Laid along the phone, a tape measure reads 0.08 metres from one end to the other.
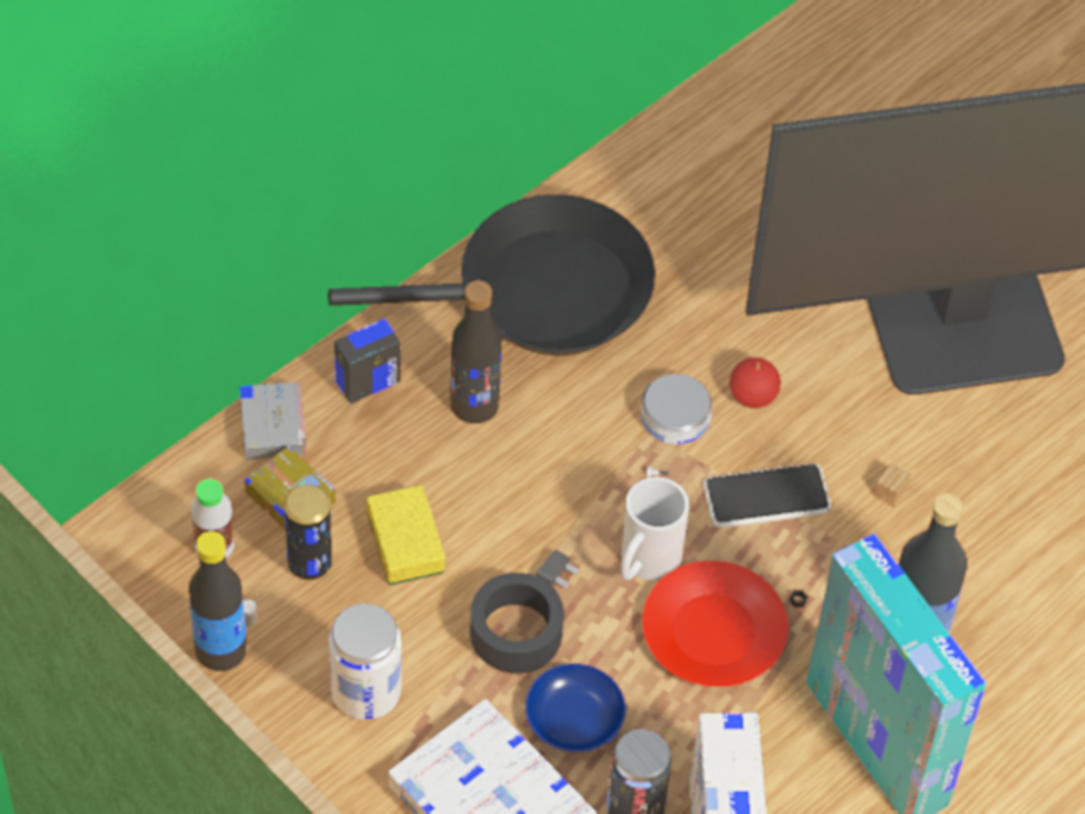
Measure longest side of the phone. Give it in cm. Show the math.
True size ≈ 8.0 cm (your figure)
There's nothing to calculate: the length is 8.0 cm.
